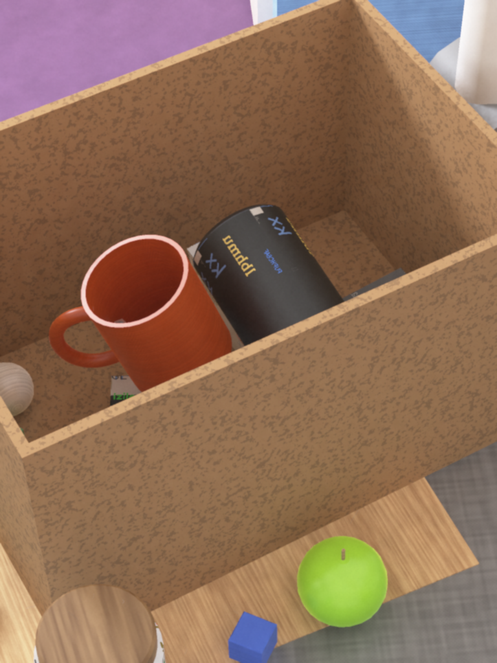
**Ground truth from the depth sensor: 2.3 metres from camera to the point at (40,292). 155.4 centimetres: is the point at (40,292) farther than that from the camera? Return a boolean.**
True

